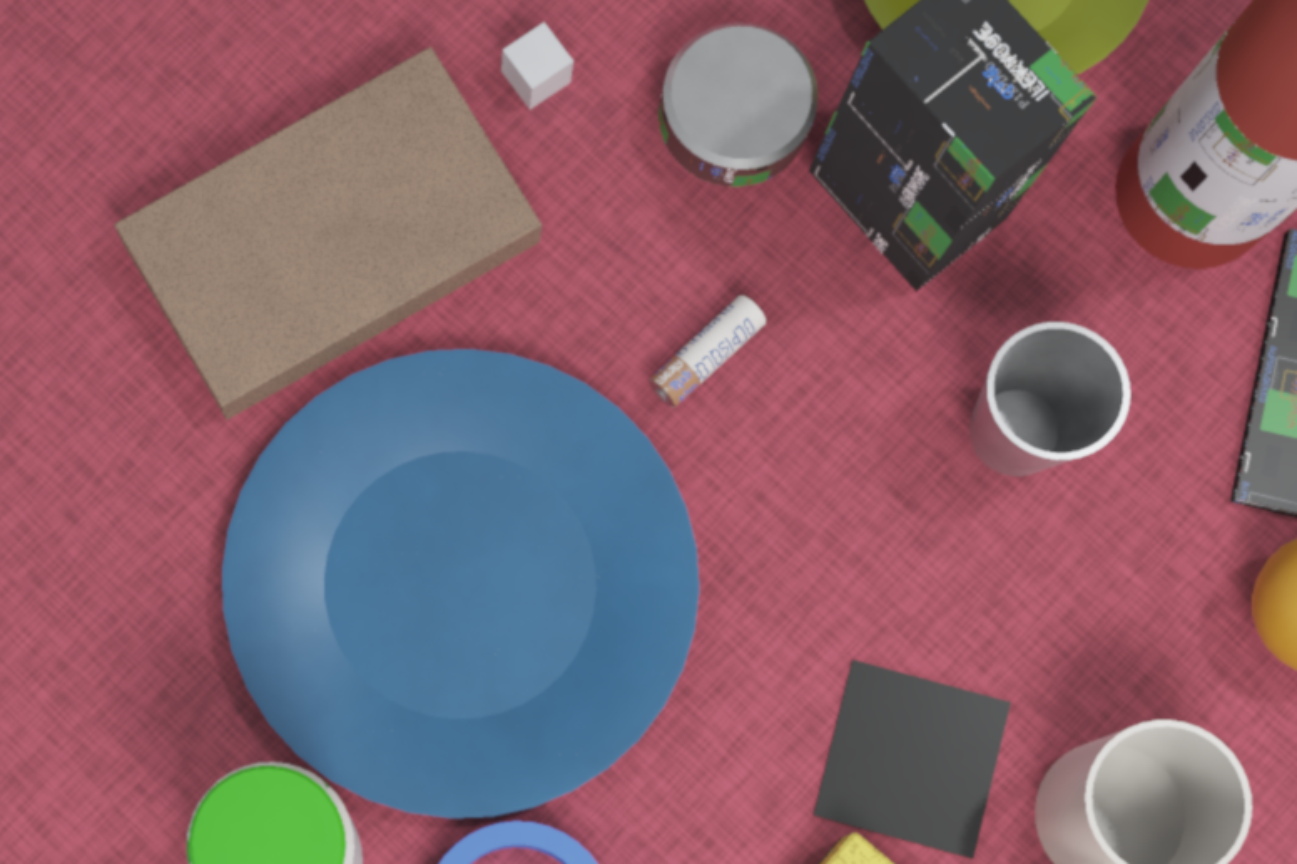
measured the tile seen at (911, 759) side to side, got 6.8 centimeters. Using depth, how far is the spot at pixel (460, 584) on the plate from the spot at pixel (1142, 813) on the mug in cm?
approximately 30 centimeters

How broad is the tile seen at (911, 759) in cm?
6.8 centimeters

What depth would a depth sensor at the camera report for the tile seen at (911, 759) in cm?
approximately 89 centimeters

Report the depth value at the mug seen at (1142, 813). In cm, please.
approximately 88.3 centimeters

